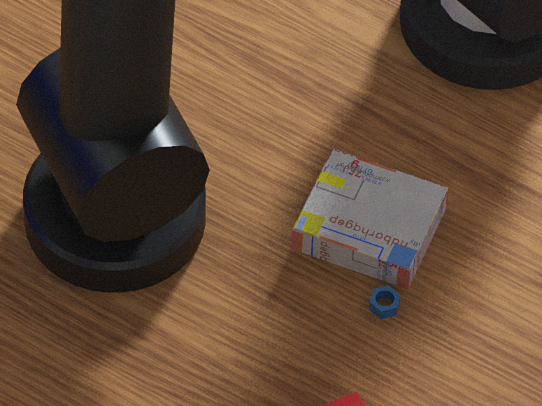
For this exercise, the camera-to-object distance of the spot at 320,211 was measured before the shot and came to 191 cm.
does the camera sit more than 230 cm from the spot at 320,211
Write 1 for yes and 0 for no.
0
